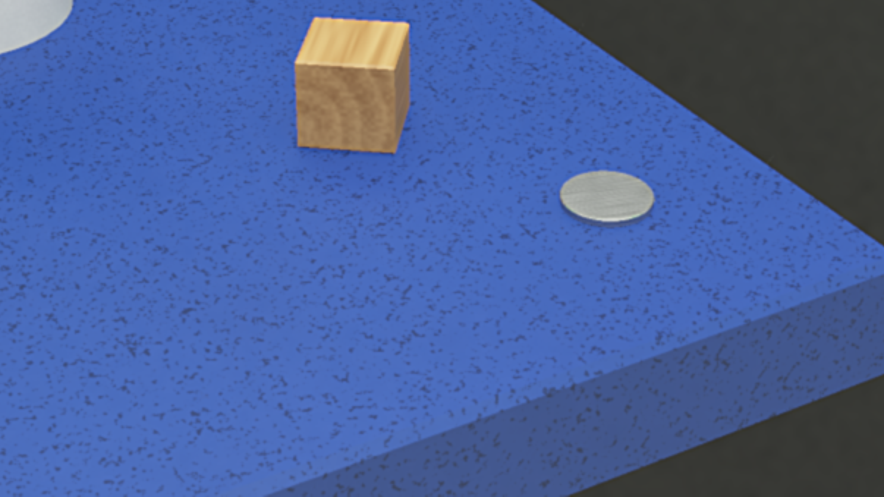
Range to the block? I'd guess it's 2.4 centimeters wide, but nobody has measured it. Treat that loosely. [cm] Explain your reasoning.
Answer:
Actual size ≈ 2.5 cm
Edge pixels: (297, 82), (408, 88)
Apparent size = √((408 − 297)² + (88 − 82)²) = 111 px
Focal length ≈ 1920 px
Depth = focal length × actual size / apparent size = 1920 × 2.5 / 111 = 43.2 cm
